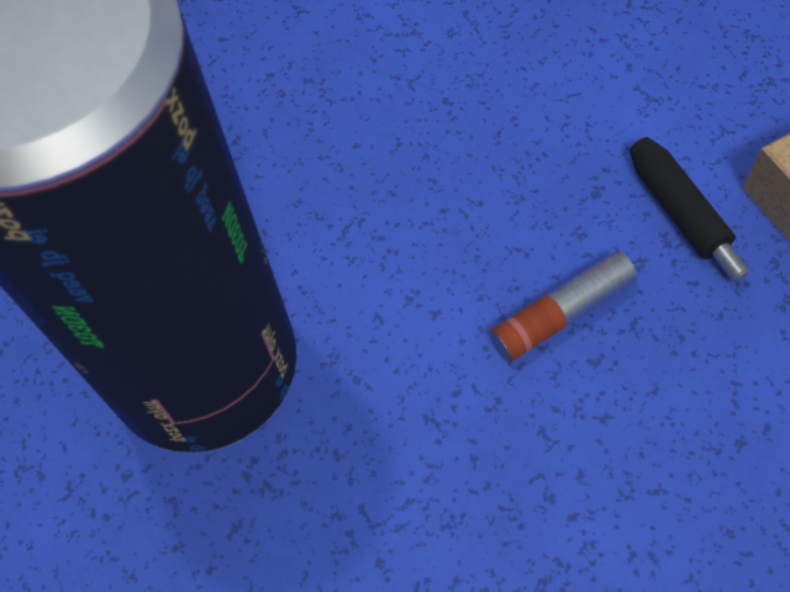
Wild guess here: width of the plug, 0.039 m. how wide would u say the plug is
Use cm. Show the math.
Distance ≈ 27.5 cm
Edges: (674, 222), (705, 197)
Span in the image = sqrt((705 - 674)^2 + (222 - 197)^2) = 40 px
Focal length ≈ 960 px
Real span = distance * span in the image / focal length = 27.5 * 40 / 960 = 1.1 cm
